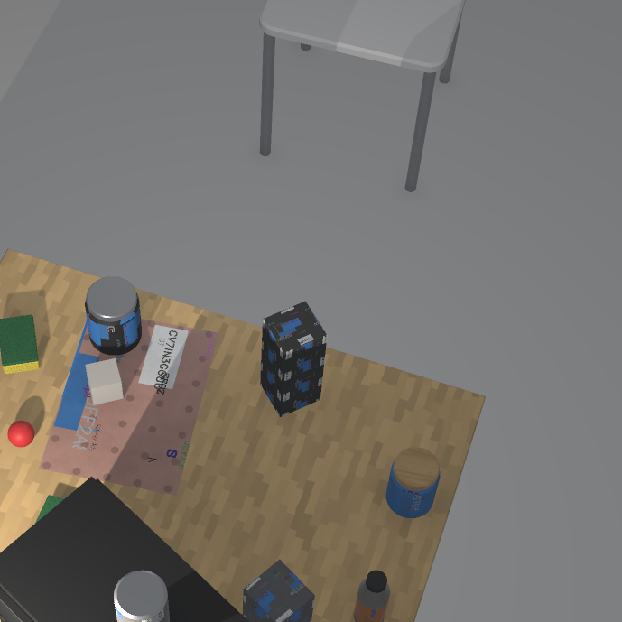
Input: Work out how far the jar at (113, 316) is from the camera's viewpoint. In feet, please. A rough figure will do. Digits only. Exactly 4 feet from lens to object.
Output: 4
